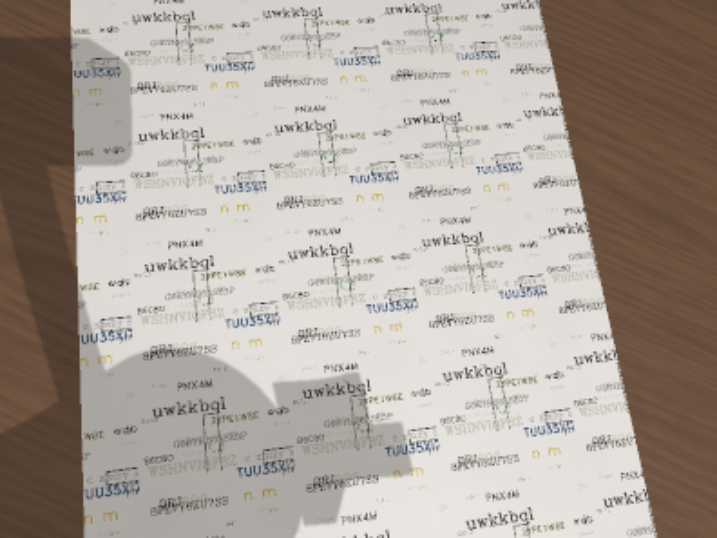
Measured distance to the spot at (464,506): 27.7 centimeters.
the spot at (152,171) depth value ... 30.2 centimeters
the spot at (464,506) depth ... 27.7 centimeters
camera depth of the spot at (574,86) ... 34.4 centimeters
